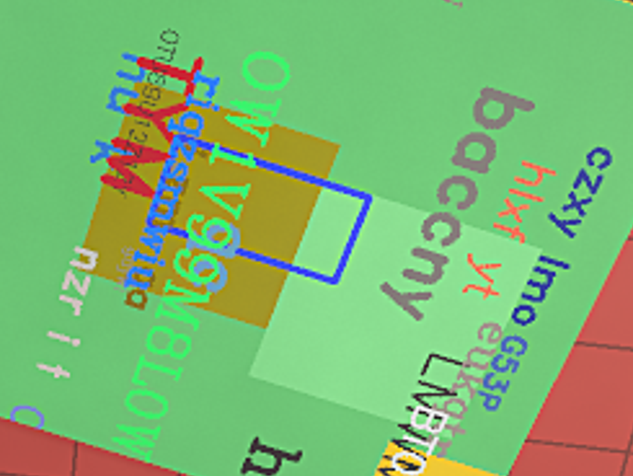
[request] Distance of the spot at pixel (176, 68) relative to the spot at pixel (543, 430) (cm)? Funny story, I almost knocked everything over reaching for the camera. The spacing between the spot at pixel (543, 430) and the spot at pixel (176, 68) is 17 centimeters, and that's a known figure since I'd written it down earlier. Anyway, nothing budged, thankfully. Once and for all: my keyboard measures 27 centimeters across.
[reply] It's 17 centimeters, as stated.
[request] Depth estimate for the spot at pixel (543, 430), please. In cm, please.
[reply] The camera is 30.9 centimeters from the spot at pixel (543, 430).
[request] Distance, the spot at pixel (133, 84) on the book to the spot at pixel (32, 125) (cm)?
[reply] I get 3 centimeters.
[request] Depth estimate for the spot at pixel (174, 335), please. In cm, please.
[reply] Depth: 25.3 centimeters.
